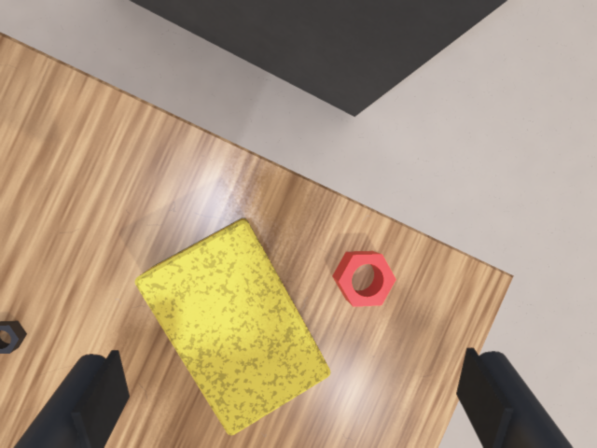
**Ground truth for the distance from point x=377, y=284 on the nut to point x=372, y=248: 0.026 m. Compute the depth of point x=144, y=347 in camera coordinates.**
About 0.247 m.

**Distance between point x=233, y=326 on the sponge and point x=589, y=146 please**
About 1.685 m.

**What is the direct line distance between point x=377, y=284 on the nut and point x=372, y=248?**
0.026 m.

